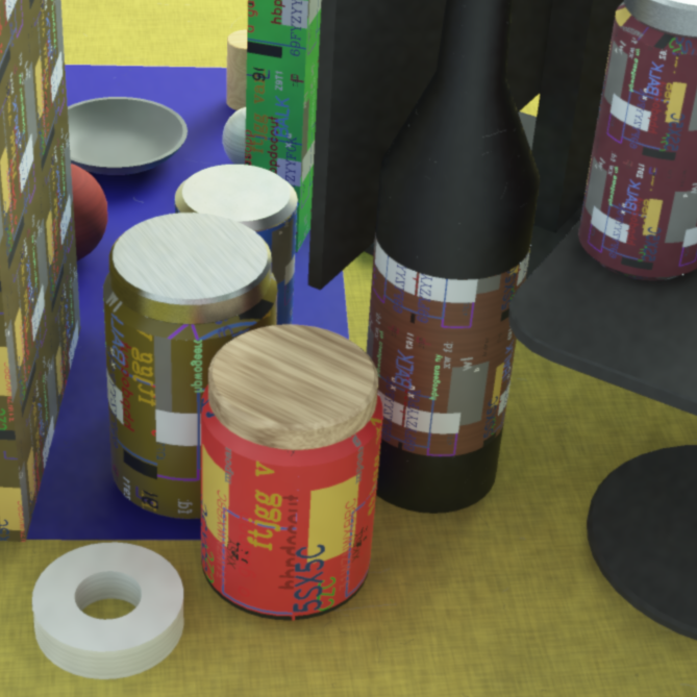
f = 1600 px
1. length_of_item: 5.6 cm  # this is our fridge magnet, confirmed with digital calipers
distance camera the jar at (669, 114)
The camera is 68 cm from the jar at (669, 114).
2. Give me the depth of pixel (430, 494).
83.7 cm or so.
